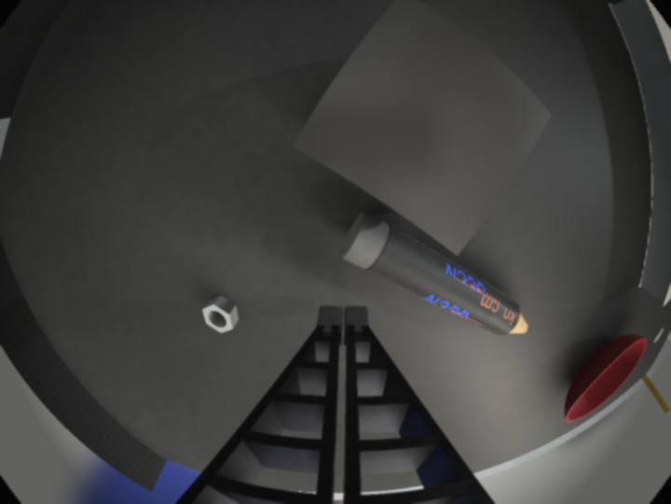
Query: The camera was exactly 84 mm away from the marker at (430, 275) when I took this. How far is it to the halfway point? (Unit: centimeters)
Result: 4.2 centimetres
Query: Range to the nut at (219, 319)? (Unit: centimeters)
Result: 12.1 centimetres
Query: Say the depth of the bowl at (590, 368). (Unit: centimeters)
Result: 10.5 centimetres
